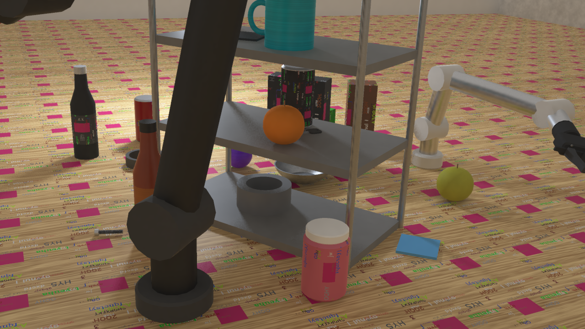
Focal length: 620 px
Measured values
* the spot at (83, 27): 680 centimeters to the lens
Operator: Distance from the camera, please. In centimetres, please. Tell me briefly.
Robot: I'll go with the given 680 centimeters.
